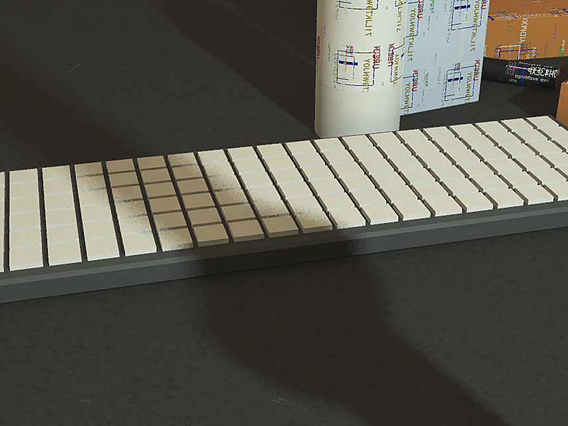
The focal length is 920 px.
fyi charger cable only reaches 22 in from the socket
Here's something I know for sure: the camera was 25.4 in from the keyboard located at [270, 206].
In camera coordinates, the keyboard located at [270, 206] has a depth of 25.4 in.
